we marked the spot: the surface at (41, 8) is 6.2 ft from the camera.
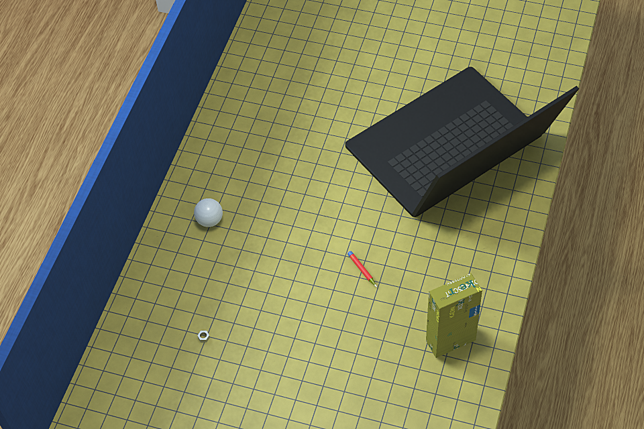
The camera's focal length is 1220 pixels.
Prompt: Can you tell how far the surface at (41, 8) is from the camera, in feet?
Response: 6.2 ft, going by the figure you gave.

